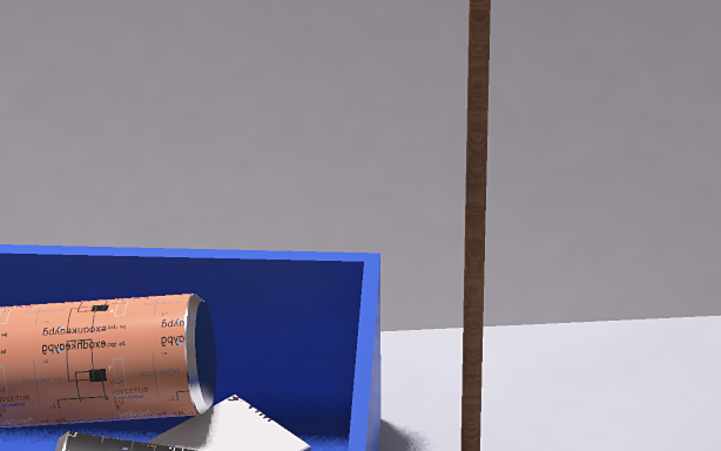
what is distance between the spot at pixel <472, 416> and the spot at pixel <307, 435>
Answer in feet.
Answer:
0.8 feet
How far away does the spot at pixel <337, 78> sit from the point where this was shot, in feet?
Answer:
11.5 feet
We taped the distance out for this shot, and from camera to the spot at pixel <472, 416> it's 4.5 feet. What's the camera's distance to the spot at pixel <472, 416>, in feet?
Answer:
4.5 feet
